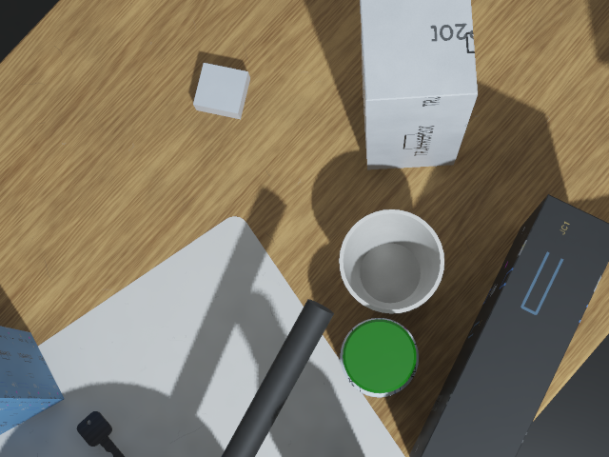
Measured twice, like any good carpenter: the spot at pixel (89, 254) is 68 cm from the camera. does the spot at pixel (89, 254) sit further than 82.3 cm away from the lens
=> no
